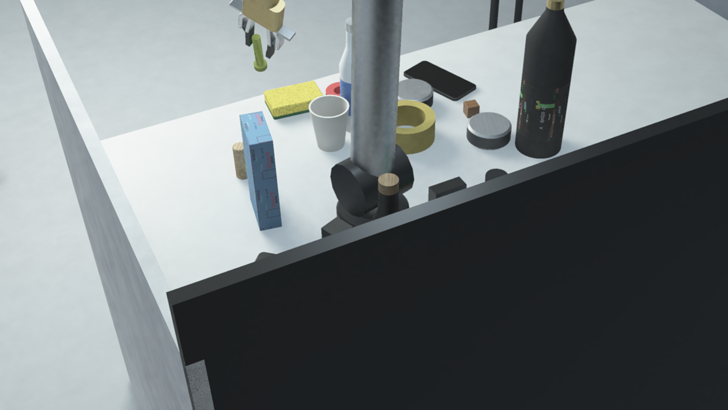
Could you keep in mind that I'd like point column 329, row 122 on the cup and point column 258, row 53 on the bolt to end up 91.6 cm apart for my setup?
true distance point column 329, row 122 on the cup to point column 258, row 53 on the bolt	17.9 cm.
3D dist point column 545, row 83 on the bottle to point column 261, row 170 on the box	52.7 cm.
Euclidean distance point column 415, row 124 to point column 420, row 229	84.2 cm.
